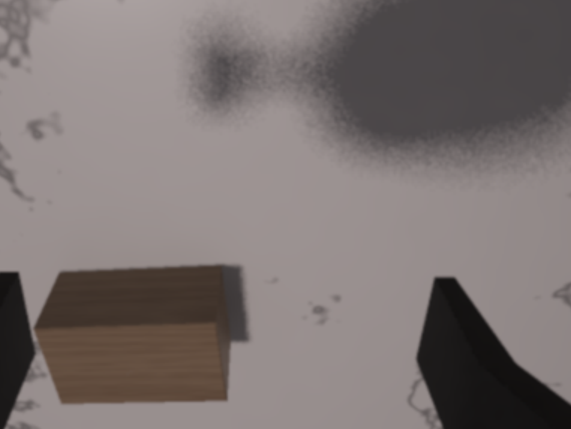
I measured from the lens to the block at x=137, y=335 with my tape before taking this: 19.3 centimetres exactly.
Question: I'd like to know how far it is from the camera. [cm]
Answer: 19.3

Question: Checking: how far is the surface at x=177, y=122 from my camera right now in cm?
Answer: 18.4

